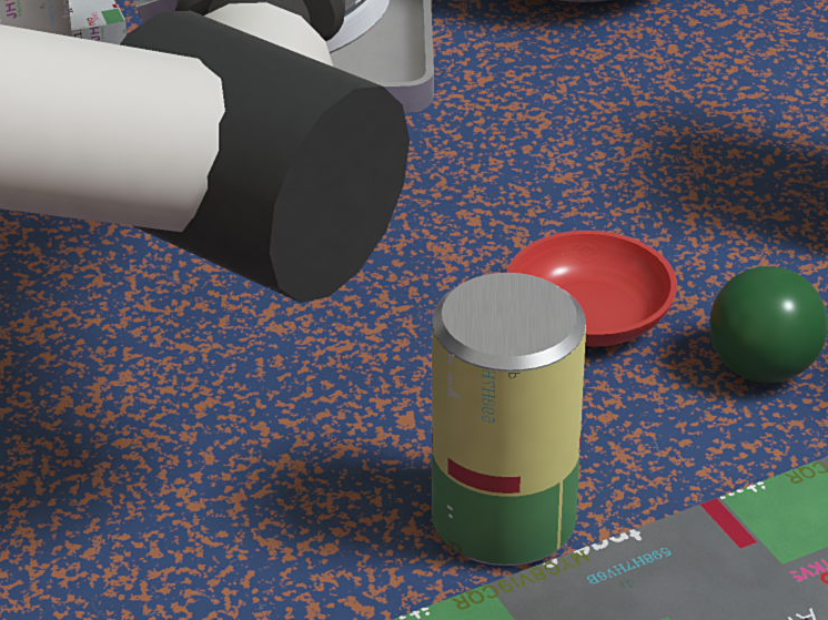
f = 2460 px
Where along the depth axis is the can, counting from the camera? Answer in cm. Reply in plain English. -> Close to 105 centimetres.
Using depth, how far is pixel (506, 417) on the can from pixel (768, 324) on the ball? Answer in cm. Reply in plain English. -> roughly 18.2 centimetres
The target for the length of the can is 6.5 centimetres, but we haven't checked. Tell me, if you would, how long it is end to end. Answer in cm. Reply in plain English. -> 13.3 centimetres or so.
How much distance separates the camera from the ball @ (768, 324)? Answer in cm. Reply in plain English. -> That's 116.8 centimetres.
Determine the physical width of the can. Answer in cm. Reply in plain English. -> My estimate is 6.5 centimetres.
